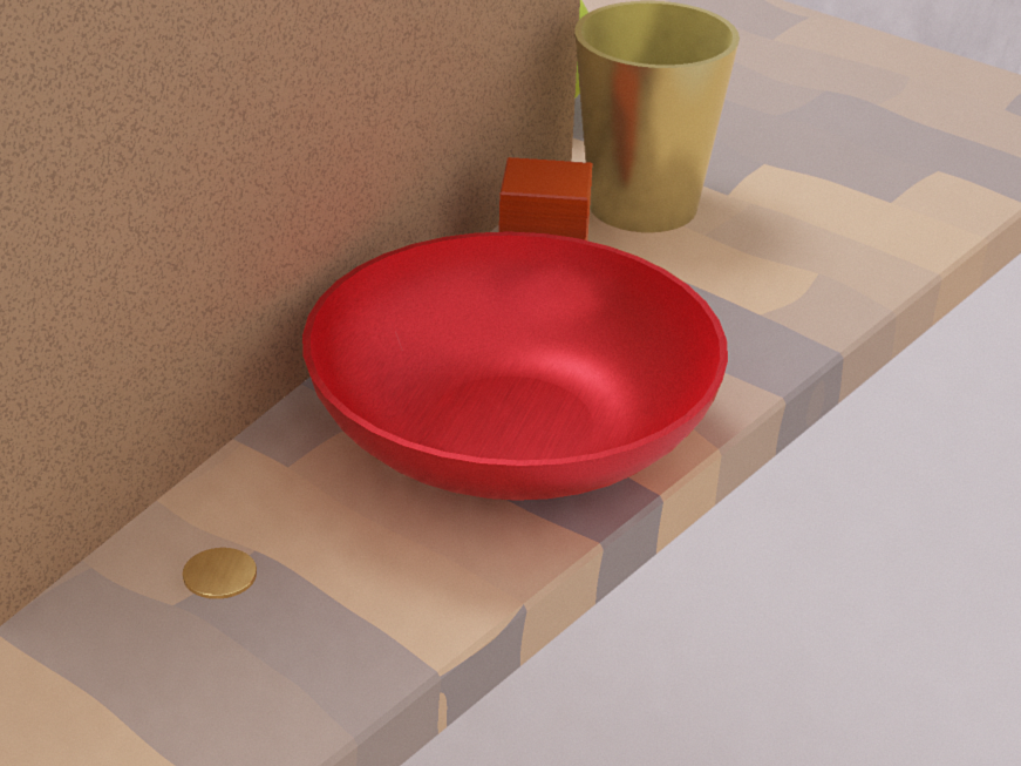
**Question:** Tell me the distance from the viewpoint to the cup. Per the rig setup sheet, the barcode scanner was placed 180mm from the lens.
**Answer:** 791mm.

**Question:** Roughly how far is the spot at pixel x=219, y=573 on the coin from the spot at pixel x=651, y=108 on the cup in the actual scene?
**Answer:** 298mm.

